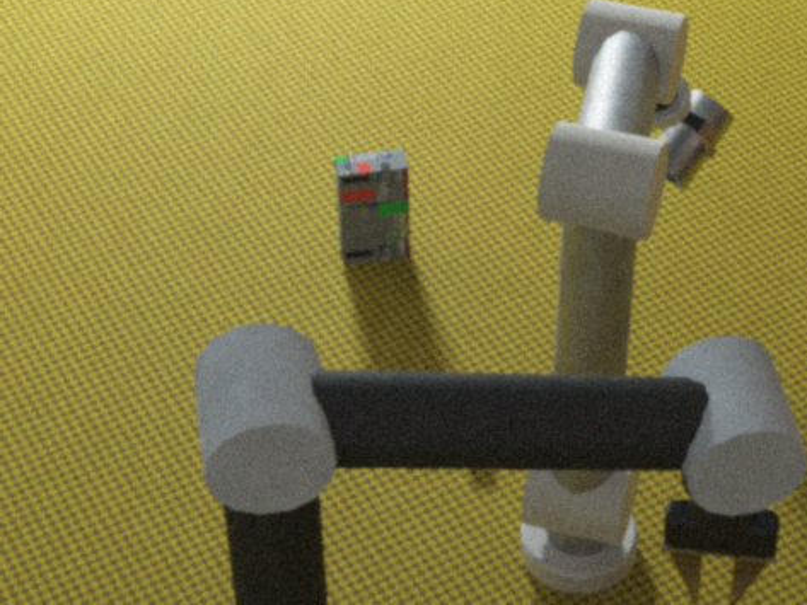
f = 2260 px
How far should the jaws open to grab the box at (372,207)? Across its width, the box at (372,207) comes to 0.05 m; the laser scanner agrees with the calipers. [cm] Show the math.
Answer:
Actual size ≈ 5.0 cm (your figure)
Answer: 5.0 cm
